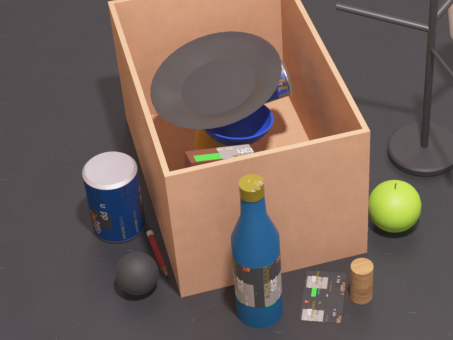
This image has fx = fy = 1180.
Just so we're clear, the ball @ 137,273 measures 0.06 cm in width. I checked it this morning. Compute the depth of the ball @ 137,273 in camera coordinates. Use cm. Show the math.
0.06 cm can't be right, so I'll go by the picture.
True size ~ 5.6 cm
Opposite edges: (117, 283), (156, 263)
Apparent size = sqrt((156 - 117)**2 + (283 - 263)**2) = 44 px
Distance from the camera = focal length * true size / apparent size = 1180 * 5.6 / 44 = 150.2 cm
